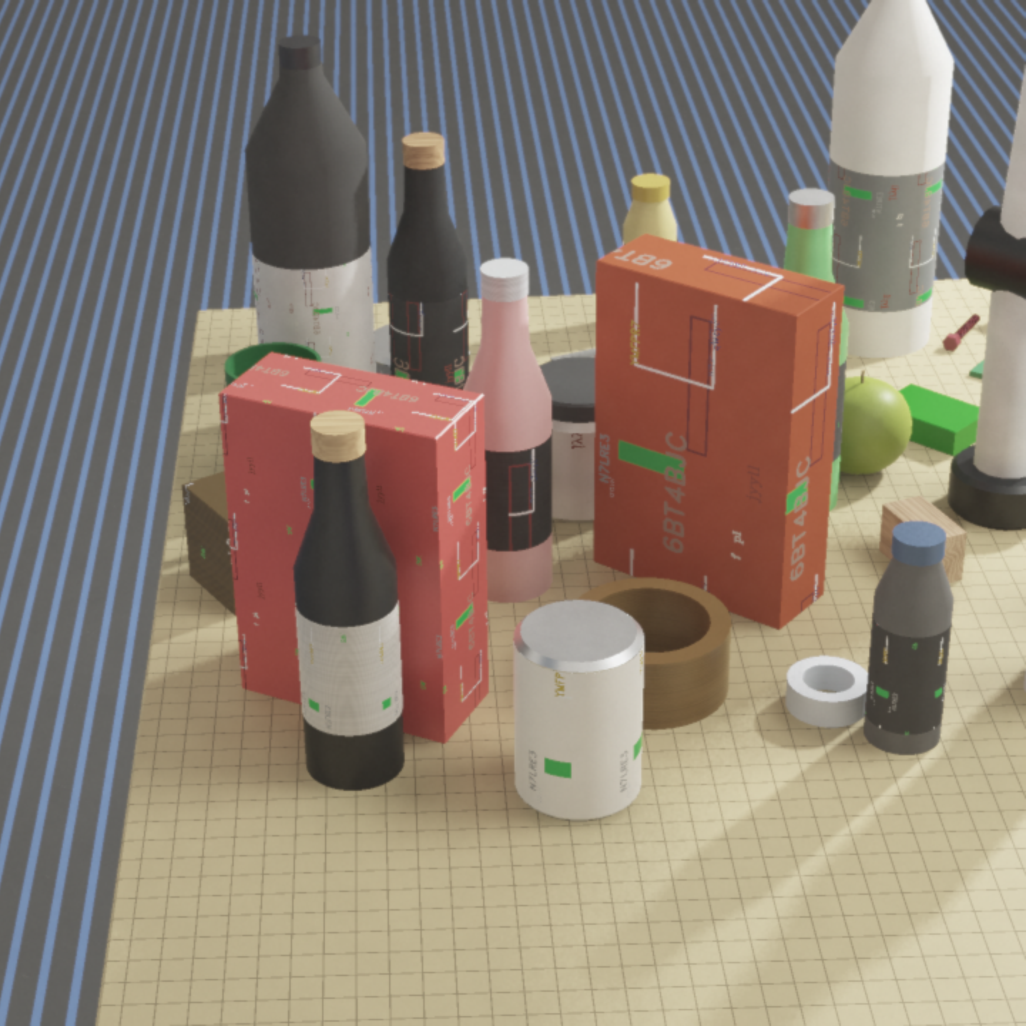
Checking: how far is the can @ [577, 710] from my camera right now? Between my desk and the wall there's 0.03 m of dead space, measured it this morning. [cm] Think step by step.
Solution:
True size ~ 12.6 cm
Endpoints: (578, 600), (578, 820)
Apparent size = 820 - 600 = 220 px
Focal length ~ 2290 px
Distance = focal length * true size / apparent size = 2290 * 12.6 / 220 = 131.2 cm
